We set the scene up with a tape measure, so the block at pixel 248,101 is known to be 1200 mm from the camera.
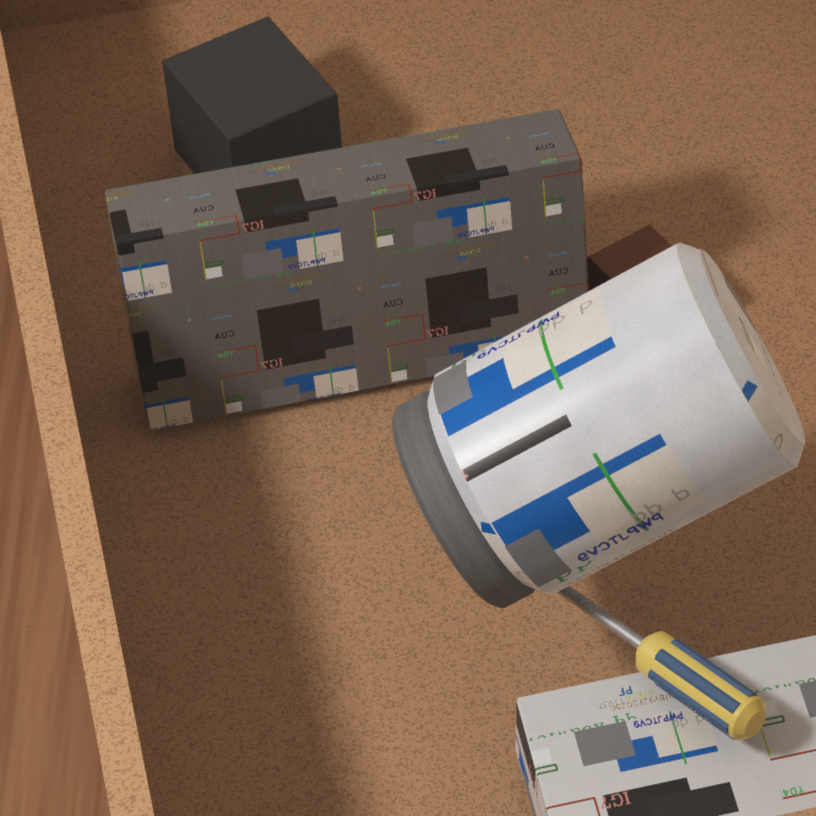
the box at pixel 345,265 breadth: 95 mm.
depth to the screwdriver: 993 mm.
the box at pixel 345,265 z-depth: 1119 mm.
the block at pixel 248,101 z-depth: 1200 mm.
